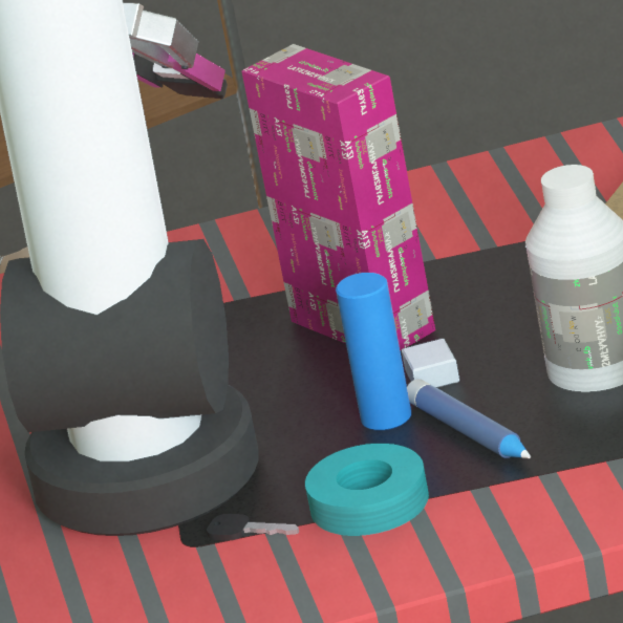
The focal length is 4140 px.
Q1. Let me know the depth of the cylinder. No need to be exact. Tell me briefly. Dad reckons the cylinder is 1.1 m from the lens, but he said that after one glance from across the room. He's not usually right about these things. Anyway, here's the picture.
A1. The depth at the cylinder is 2.4 m.

